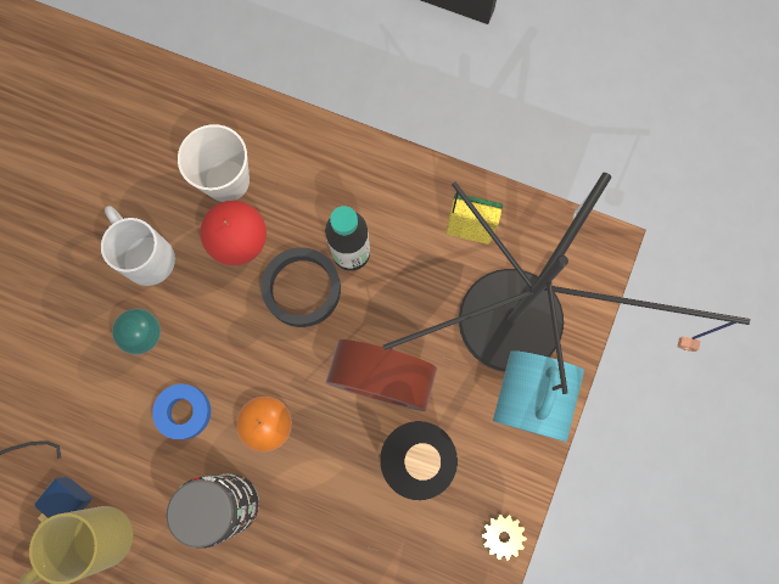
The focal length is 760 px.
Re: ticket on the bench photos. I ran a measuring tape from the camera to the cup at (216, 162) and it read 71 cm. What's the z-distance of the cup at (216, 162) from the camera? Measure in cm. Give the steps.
Distance = 71.0 cm (your figure)
So the depth is 71.0 cm.
